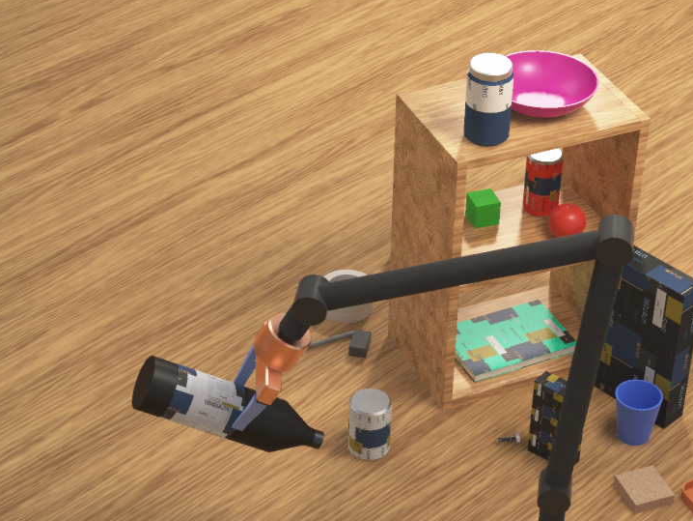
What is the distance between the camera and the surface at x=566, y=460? 2.78 meters
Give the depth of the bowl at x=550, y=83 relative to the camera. 3.14 meters
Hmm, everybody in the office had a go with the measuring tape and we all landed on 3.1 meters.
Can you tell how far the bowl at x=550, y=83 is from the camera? 3.1 meters
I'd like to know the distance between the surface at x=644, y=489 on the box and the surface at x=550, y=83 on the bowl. 0.71 meters
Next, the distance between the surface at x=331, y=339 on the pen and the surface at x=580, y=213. 0.54 meters
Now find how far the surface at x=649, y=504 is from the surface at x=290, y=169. 1.21 meters
